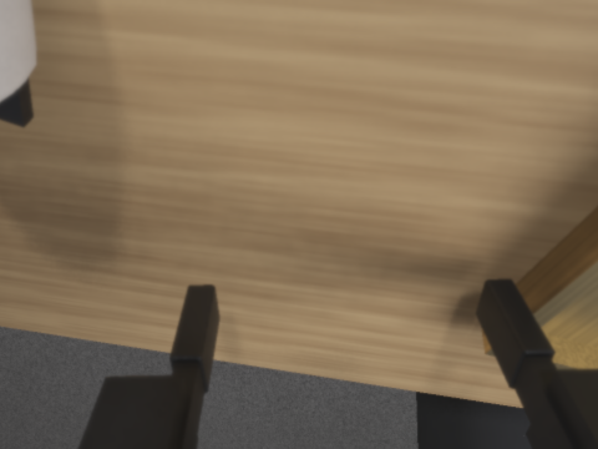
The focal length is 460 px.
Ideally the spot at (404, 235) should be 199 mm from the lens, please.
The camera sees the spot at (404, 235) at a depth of 122 mm.
